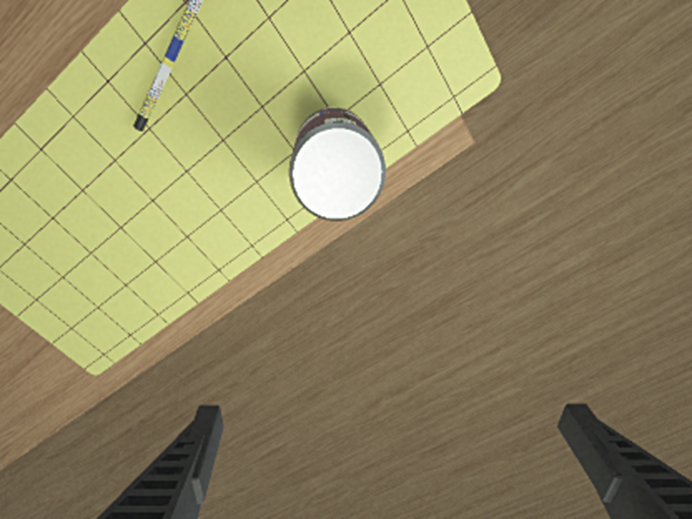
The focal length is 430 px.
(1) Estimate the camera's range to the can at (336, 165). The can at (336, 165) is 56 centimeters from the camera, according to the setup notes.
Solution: 56 centimeters
